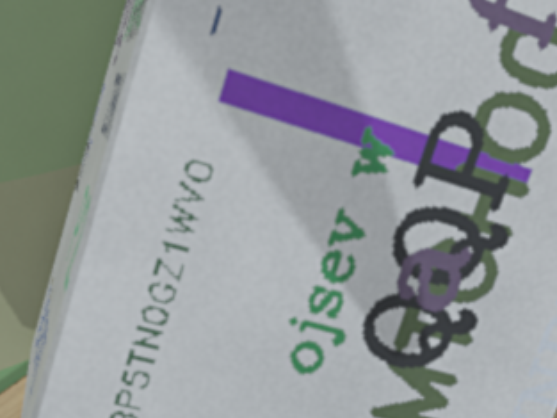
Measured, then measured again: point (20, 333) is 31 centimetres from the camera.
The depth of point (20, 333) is 31 centimetres.
